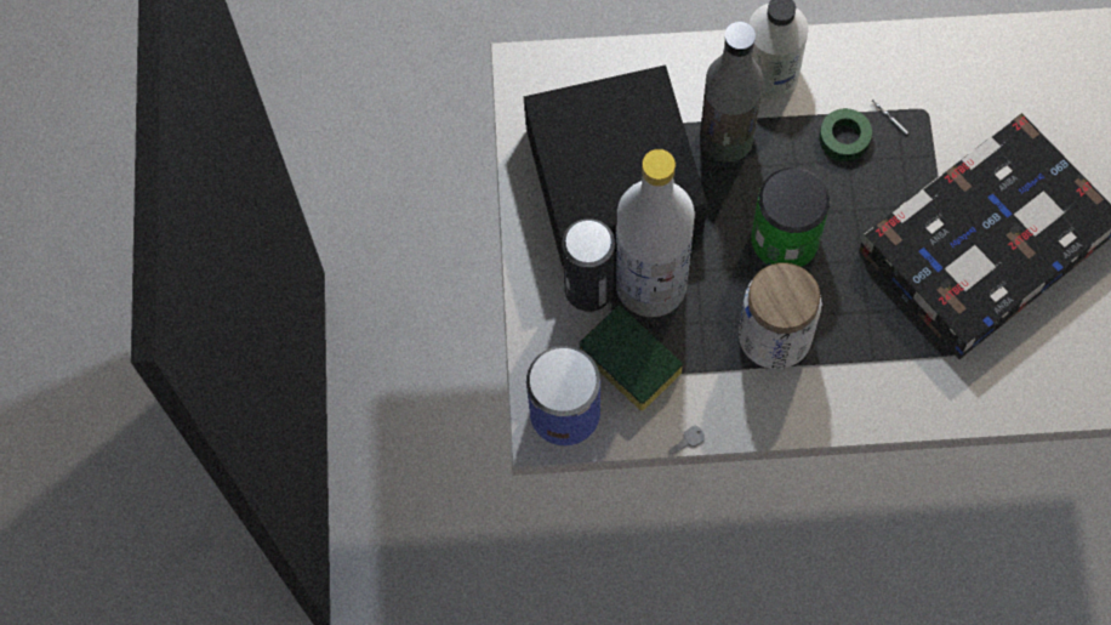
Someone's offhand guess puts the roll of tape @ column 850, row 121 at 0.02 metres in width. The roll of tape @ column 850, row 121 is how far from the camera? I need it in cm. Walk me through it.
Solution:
Physical size ≈ 5.3 cm
Edges: (822, 129), (869, 140)
Size in pixels = √((869 - 822)² + (140 - 129)²) = 48 px
Focal length ≈ 1930 px
Depth = focal length × physical size / size in pixels = 1930 × 5.3 / 48 = 213.1 cm
